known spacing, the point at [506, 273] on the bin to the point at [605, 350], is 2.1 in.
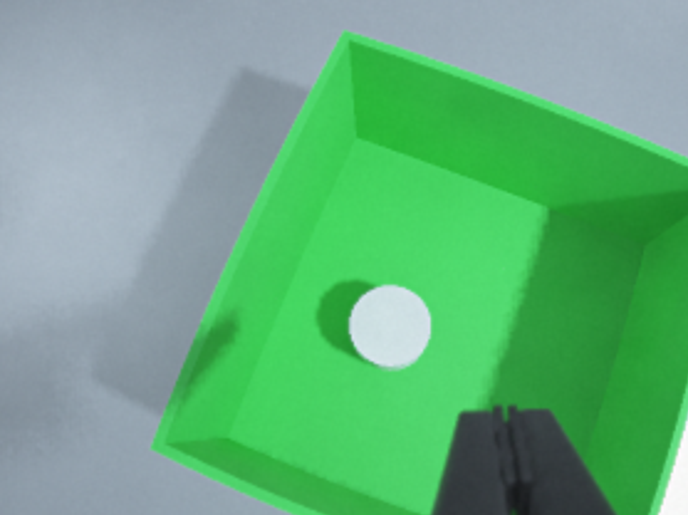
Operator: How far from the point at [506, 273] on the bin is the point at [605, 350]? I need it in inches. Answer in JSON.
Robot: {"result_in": 2.1}
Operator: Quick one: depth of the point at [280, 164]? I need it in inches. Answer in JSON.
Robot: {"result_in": 7.2}
